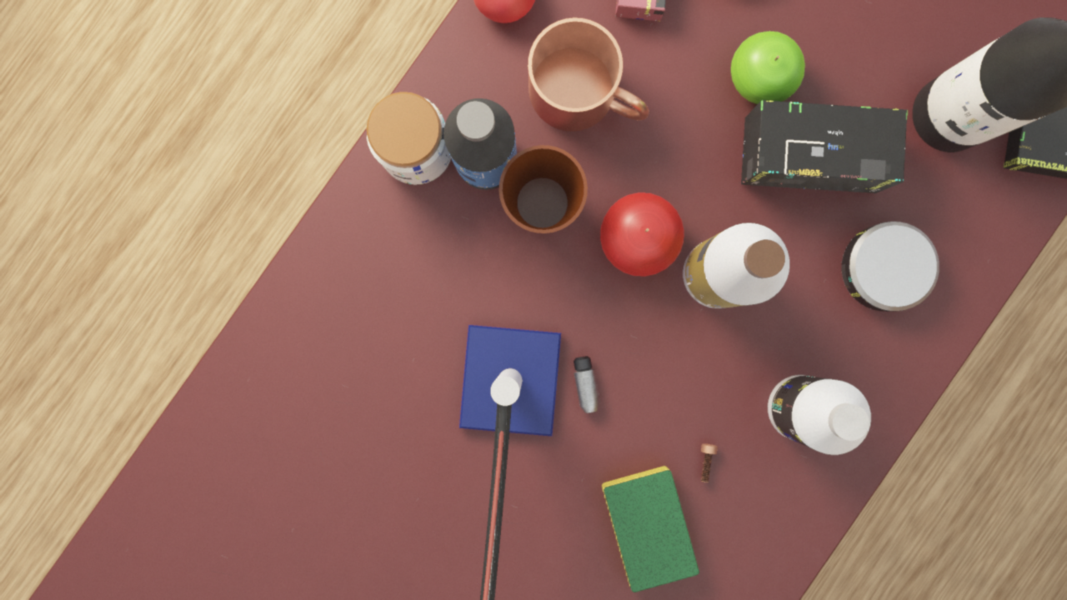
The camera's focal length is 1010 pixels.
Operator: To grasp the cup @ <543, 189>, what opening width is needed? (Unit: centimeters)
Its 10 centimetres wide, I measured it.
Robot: 10cm
